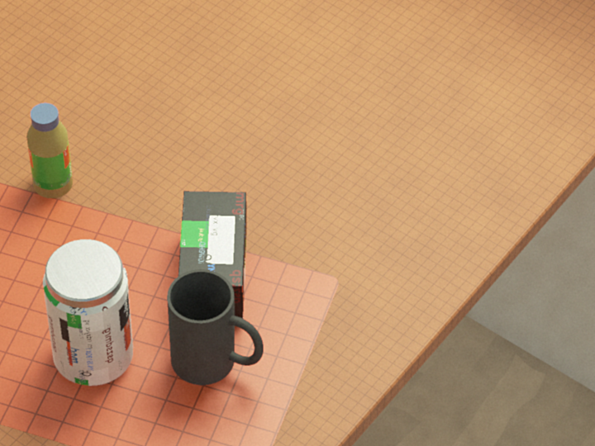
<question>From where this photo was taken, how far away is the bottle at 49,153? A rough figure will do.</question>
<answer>2.2 meters.</answer>
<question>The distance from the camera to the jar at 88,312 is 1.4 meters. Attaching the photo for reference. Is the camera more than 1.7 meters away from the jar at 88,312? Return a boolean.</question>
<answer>false</answer>
